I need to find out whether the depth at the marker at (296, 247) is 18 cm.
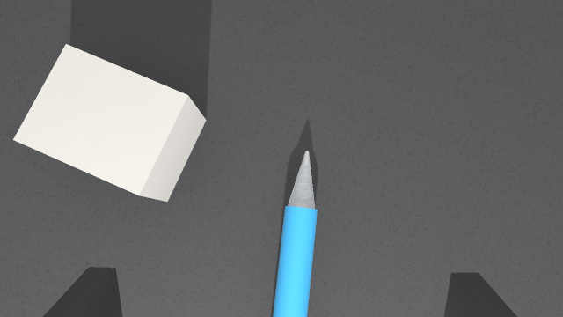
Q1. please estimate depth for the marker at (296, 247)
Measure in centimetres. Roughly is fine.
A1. 20 cm

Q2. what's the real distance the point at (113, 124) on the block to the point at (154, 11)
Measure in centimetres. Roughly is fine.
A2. 9 cm

